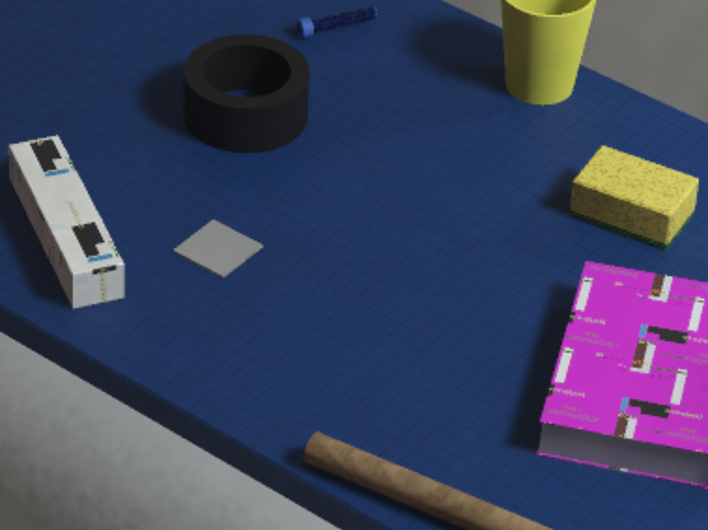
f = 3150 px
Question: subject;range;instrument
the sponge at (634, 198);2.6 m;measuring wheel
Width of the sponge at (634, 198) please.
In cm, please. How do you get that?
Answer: Distance from the camera ≈ 260.0 cm (your figure)
Endpoints: (621, 233), (646, 161)
Span in pixels = sqrt((646 - 621)^2 + (233 - 161)^2) = 76 px
True span = distance from the camera * span in pixels / focal length = 260.0 * 76 / 3150 = 6.3 cm
